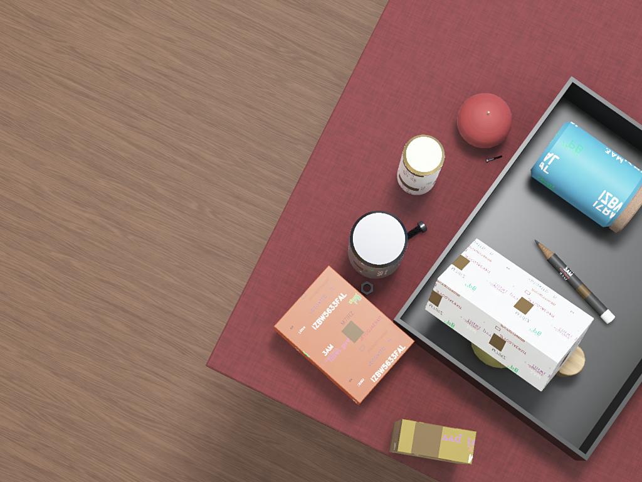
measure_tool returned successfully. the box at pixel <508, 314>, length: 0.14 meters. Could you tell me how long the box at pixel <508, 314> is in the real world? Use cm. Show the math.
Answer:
Real span ≈ 14.0 cm (given)
No estimate is needed, so the answer is 14.0 cm.
